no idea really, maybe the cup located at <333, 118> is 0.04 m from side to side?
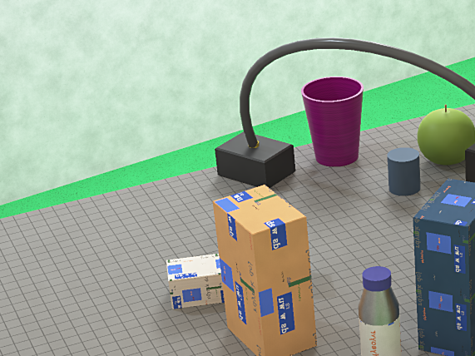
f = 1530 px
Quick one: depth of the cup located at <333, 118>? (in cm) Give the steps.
Actual size ≈ 7.0 cm
Edges: (308, 121), (360, 121)
Size in pixels = 360 − 308 = 52 px
Distance from the camera = focal length × actual size / size in pixels = 1530 × 7.0 / 52 = 206.0 cm
